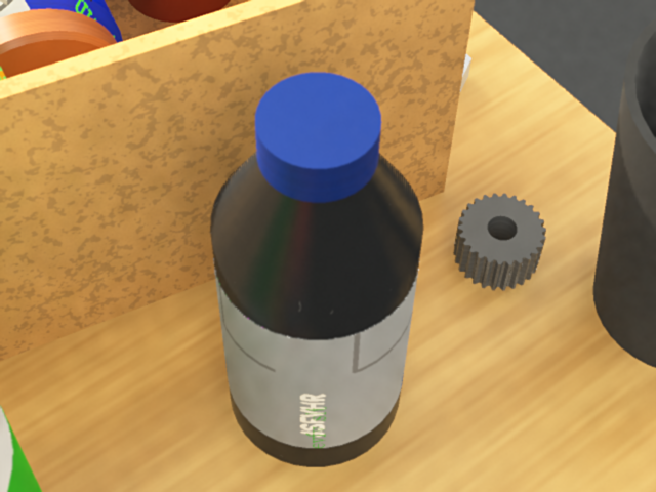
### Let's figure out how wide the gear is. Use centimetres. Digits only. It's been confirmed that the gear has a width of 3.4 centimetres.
3.4

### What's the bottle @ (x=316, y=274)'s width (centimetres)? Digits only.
6.3

